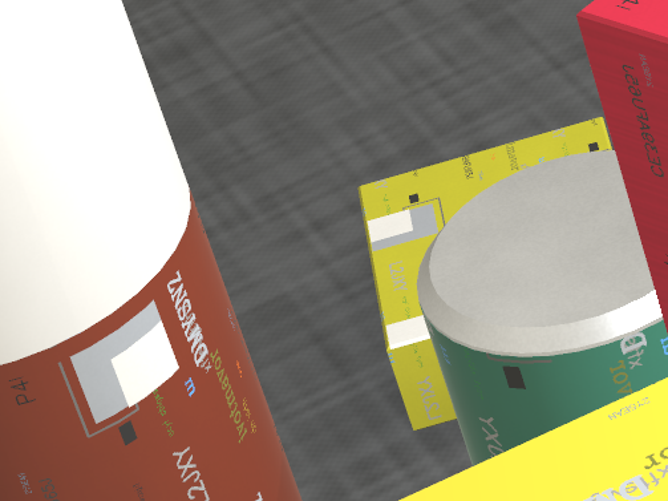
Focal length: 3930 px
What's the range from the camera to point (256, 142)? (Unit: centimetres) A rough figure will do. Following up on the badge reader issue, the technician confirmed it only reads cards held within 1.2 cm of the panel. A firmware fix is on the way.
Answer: 117 cm
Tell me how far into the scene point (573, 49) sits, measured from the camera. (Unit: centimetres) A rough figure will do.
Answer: 116 cm
